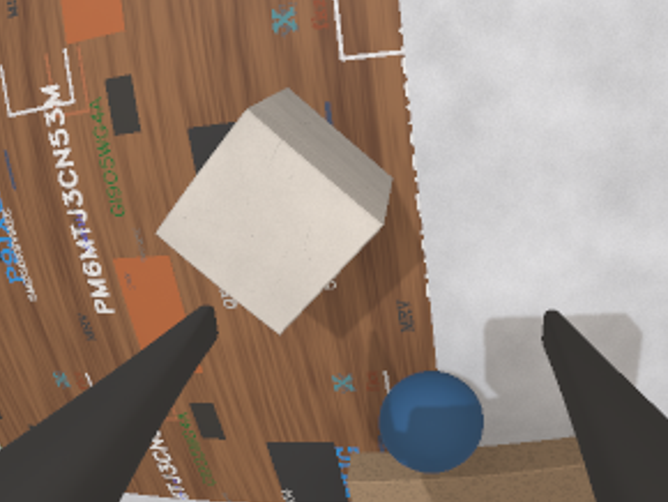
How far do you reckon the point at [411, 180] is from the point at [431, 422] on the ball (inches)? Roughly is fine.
~4 inches

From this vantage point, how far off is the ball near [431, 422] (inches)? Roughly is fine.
~8 inches

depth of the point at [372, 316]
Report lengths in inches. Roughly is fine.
~9 inches

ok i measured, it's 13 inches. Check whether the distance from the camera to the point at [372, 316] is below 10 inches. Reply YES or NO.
NO

